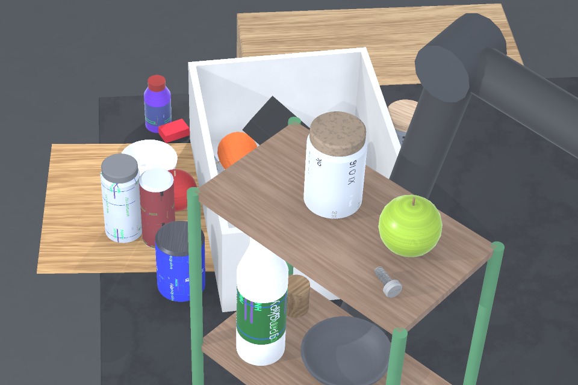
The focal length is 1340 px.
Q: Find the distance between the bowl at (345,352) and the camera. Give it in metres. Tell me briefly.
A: That's 1.64 m.
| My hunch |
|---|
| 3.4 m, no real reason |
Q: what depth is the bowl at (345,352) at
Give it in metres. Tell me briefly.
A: Roughly 1.64 m from the viewpoint.
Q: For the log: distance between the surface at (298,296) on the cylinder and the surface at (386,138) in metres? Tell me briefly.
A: They're about 0.53 m apart.
